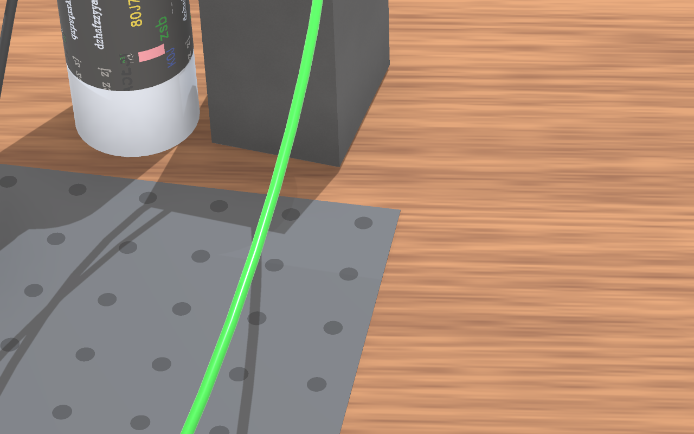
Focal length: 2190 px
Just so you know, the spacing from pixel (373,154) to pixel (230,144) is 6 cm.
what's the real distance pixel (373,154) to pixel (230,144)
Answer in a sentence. The straight-line distance between pixel (373,154) and pixel (230,144) is 6 cm.
